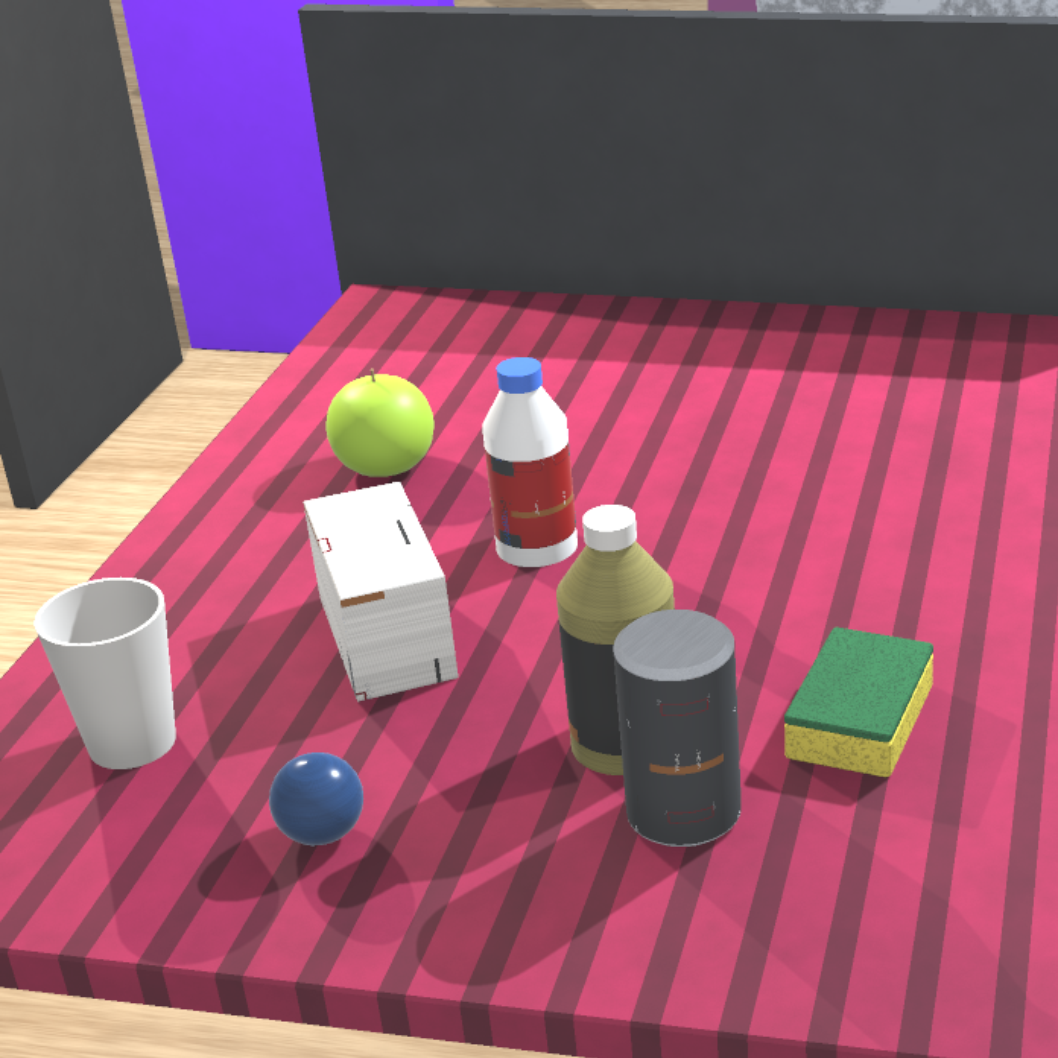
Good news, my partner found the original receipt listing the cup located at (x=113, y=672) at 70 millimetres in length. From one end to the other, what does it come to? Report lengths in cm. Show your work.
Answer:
Actual size = 7.0 cm (from the question)
No estimate is needed, so the answer is 7.0 cm.
